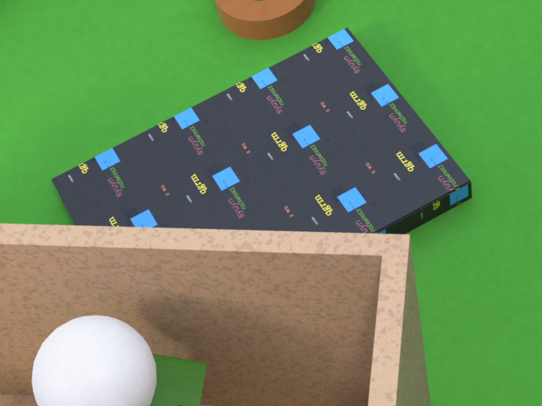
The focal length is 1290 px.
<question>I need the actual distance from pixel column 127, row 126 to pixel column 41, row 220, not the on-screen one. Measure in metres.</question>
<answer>0.085</answer>
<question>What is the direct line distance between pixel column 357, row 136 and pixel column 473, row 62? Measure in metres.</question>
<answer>0.099</answer>
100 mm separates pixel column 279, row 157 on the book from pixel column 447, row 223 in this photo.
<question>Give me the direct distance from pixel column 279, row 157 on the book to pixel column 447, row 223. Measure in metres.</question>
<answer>0.1</answer>
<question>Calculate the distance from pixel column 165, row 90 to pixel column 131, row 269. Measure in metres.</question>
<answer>0.251</answer>
